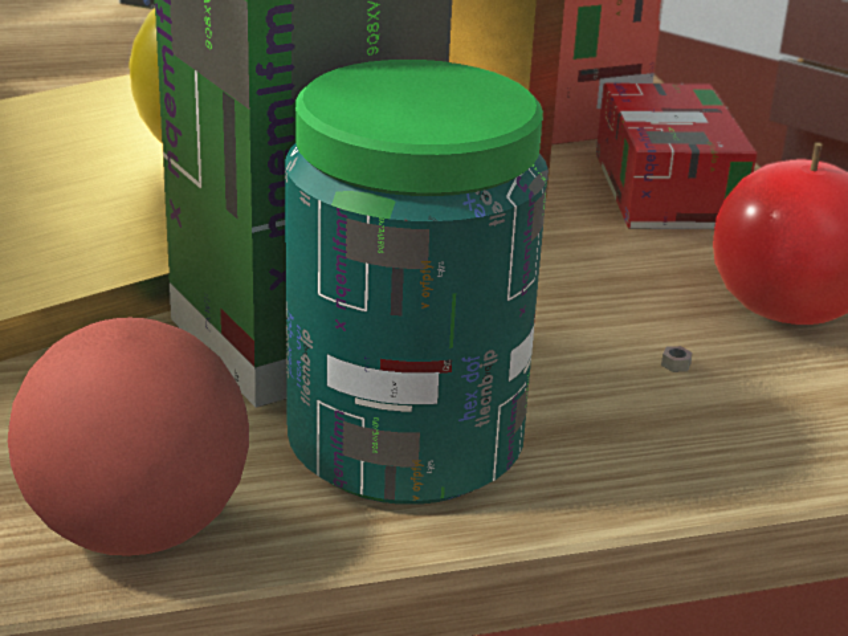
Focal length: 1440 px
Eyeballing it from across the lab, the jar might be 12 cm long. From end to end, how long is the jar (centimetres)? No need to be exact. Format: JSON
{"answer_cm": 13}
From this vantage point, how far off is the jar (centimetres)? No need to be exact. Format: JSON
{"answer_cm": 39}
